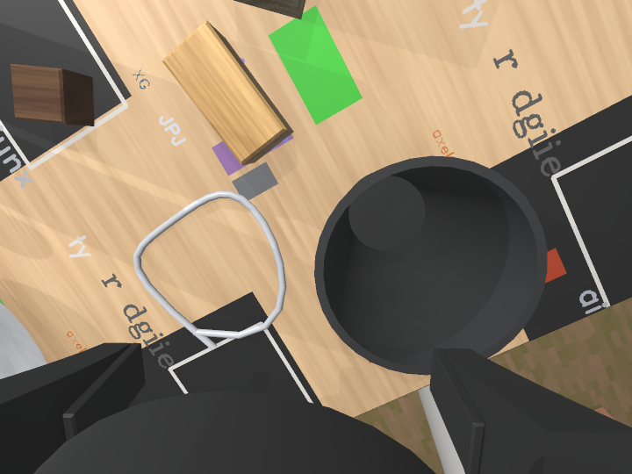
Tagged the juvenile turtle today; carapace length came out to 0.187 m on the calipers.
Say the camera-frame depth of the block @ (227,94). Around 0.192 m
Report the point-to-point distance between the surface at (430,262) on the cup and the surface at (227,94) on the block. Around 0.133 m
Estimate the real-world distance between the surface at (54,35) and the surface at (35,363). Around 0.205 m
